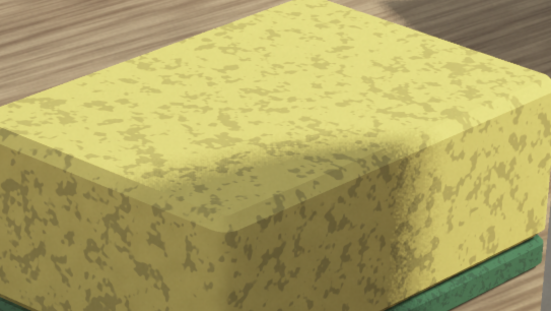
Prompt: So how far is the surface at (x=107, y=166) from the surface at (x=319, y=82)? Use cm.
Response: Around 5.6 centimetres.

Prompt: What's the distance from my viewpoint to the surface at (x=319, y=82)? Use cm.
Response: Close to 56.6 centimetres.

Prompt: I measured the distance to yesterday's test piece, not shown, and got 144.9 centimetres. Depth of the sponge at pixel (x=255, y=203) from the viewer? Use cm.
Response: The camera is 51.5 centimetres from the sponge at pixel (x=255, y=203).

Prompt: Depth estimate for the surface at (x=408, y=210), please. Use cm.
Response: It's about 54.7 centimetres away.

